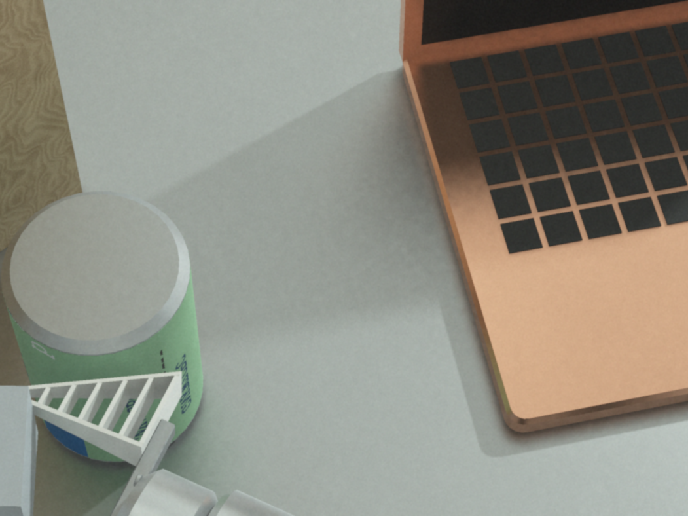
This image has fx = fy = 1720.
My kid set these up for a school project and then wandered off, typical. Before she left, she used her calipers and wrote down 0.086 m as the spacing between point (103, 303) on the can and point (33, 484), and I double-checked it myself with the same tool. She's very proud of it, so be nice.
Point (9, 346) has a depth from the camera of 0.892 m.
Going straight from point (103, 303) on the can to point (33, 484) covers 0.086 m.
